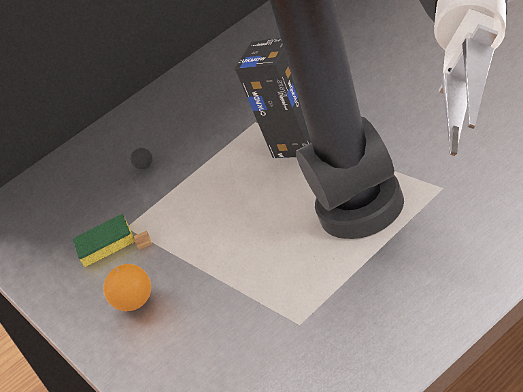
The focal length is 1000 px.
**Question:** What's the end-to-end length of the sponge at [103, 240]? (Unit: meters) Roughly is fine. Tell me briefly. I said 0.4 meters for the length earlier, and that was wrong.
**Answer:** It's 0.1 meters long.

